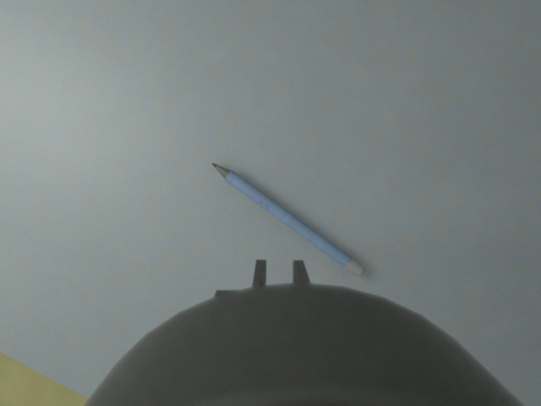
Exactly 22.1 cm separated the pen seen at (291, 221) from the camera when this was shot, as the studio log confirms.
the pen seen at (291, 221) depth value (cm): 22.1
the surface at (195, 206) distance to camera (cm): 23.3
